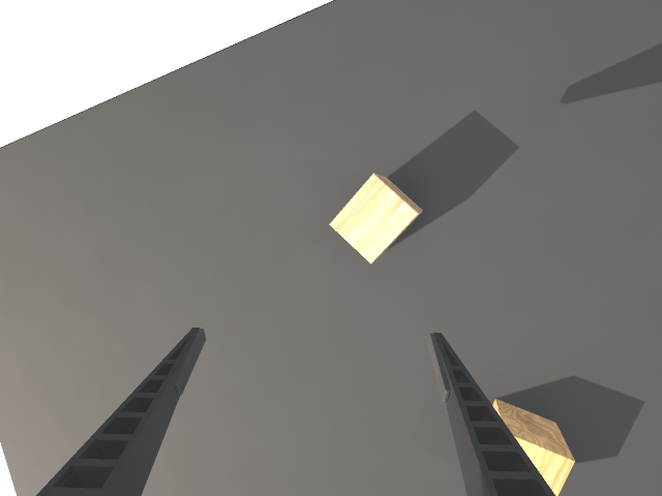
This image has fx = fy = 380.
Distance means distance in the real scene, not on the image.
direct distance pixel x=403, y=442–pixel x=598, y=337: 15.6 centimetres
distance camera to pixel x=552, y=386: 25.5 centimetres
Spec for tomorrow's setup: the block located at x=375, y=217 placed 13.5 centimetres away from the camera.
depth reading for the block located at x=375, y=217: 22.1 centimetres
